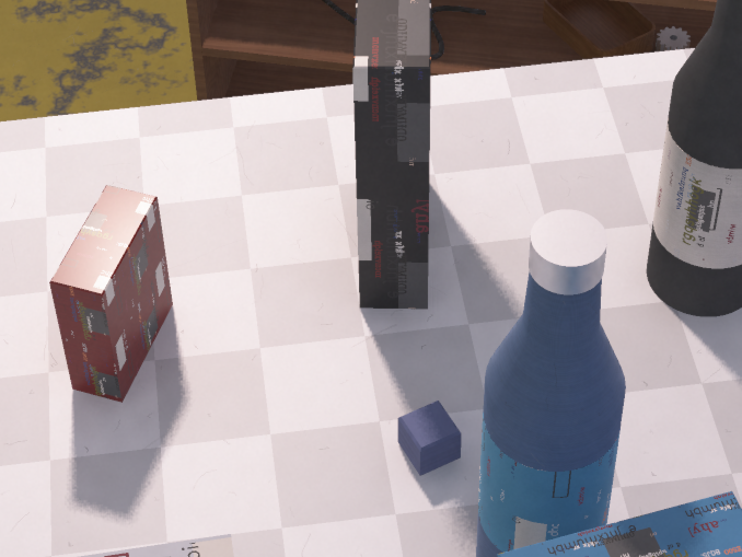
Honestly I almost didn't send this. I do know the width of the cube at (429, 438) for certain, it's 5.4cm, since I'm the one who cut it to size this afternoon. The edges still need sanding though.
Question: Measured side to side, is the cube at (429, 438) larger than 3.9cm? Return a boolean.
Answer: true

